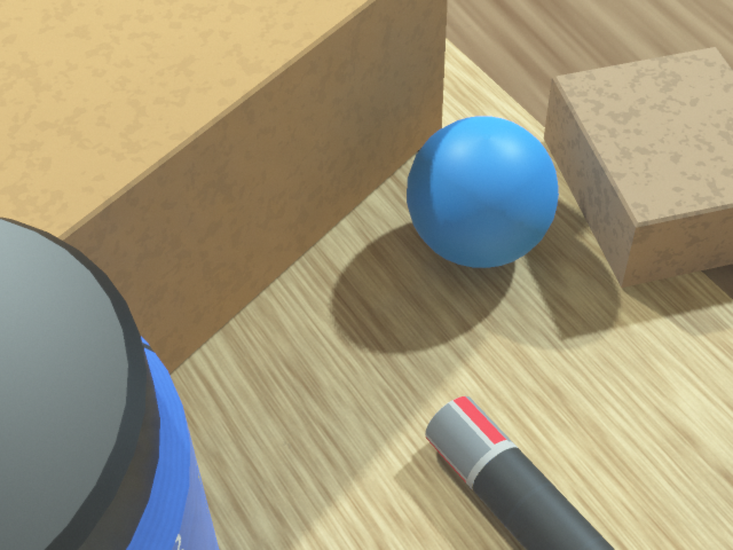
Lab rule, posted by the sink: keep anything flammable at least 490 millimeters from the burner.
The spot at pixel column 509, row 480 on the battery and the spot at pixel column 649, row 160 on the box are 99 millimeters apart.
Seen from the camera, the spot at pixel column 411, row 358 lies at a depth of 290 millimeters.
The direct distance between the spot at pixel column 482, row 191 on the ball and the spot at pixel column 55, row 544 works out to 173 millimeters.
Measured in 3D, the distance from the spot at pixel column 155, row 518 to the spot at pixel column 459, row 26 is 265 millimeters.
